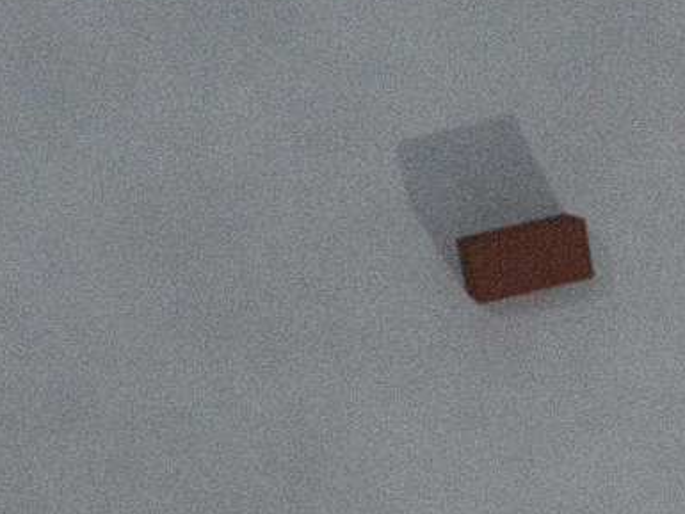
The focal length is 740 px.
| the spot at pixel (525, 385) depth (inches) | 11 |
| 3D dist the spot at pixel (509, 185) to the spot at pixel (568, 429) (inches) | 3.8 |
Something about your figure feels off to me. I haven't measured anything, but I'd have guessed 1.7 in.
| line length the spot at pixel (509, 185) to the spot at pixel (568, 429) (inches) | 3.8 |
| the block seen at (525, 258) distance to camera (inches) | 9.9 |
